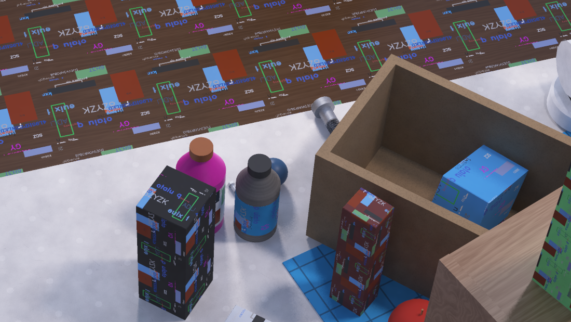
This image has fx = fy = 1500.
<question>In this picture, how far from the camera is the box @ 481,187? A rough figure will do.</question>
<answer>Approx. 1.9 meters</answer>
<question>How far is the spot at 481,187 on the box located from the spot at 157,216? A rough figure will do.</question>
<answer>Approx. 0.4 meters</answer>
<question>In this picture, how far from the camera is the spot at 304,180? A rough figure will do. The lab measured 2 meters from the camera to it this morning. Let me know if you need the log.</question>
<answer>2 meters</answer>
